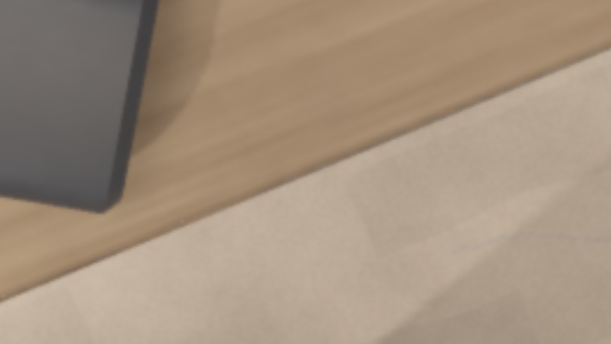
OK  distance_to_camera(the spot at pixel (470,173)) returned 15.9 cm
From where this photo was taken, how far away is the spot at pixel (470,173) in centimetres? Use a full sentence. Seen from the camera, the spot at pixel (470,173) lies at a depth of 15.9 cm.
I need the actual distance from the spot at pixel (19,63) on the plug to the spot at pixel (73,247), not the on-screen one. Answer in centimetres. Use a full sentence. Between the spot at pixel (19,63) on the plug and the spot at pixel (73,247), the distance is 3.5 cm.
